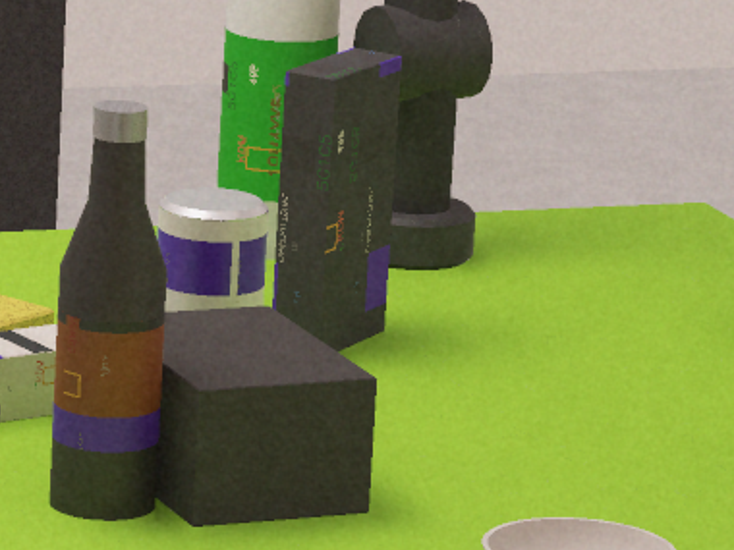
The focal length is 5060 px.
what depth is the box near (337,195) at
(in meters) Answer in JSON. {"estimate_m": 3.15}
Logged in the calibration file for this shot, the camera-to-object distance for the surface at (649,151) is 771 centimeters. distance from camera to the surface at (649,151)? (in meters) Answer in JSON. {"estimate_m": 7.71}
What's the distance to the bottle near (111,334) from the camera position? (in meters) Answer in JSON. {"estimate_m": 2.8}
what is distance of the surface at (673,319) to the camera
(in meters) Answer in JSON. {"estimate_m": 3.31}
